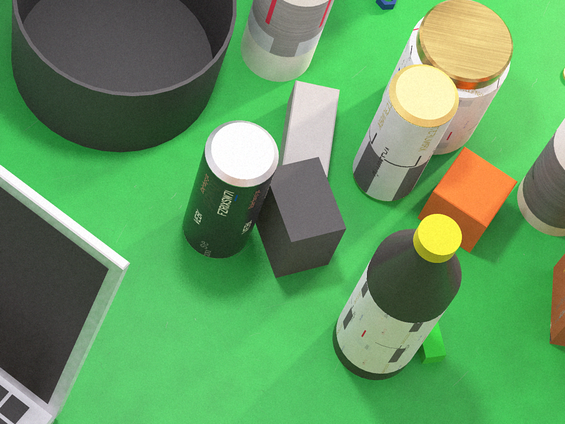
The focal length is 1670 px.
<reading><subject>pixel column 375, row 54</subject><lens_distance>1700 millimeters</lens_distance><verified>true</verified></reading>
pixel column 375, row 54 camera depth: 1700 millimeters
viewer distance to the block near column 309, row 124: 1599 millimeters
